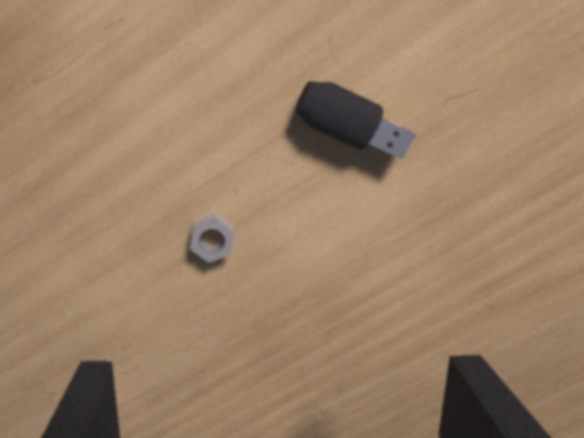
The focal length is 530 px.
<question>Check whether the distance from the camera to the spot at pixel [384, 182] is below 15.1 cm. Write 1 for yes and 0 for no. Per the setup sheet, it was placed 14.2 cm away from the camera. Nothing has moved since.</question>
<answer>1</answer>
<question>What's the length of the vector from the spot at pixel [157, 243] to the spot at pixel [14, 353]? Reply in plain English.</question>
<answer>I get 5.5 cm.</answer>
